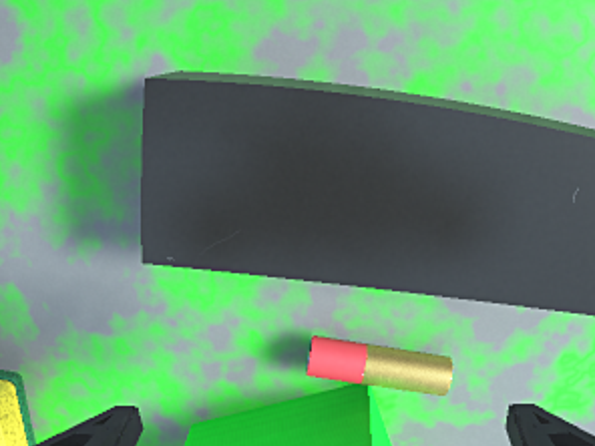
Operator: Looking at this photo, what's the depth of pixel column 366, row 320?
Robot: approximately 198 mm
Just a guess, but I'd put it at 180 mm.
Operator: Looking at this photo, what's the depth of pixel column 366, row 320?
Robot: approximately 198 mm
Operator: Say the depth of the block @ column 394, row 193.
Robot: approximately 150 mm
